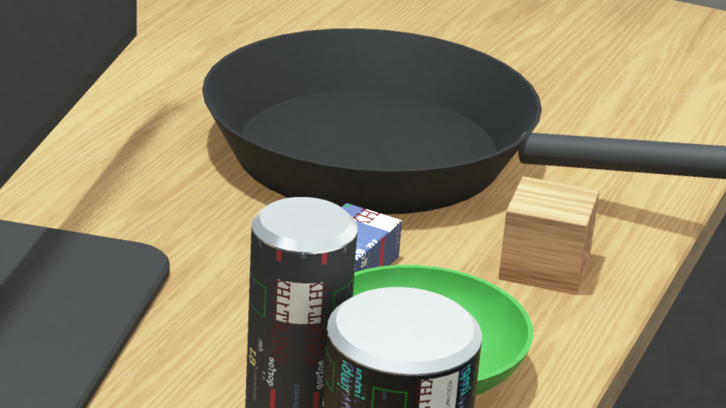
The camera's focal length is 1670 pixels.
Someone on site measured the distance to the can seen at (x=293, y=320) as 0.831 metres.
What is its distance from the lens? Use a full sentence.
Measured from the camera, the can seen at (x=293, y=320) is 0.831 metres away.
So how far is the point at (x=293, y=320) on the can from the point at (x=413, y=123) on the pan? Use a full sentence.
Going straight from the point at (x=293, y=320) on the can to the point at (x=413, y=123) on the pan covers 0.433 metres.
